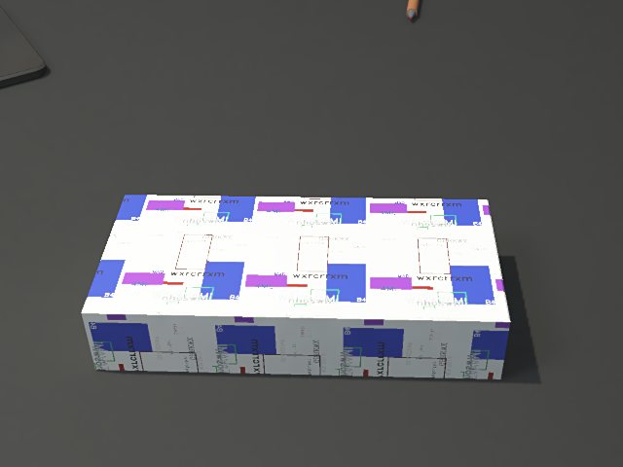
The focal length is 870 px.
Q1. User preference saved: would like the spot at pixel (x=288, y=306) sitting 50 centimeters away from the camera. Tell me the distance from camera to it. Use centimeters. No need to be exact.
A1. 37 centimeters

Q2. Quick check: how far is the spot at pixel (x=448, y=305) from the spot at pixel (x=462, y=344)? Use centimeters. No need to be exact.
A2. 2 centimeters

